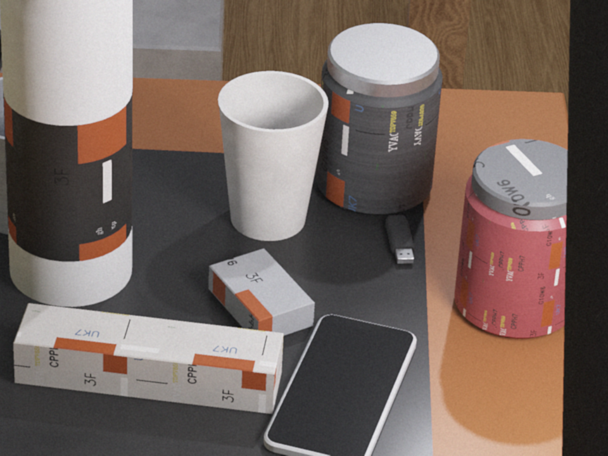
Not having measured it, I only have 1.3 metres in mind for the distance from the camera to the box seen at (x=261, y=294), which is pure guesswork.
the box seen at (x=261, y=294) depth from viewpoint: 1.7 metres
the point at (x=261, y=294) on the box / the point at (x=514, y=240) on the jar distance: 0.2 metres
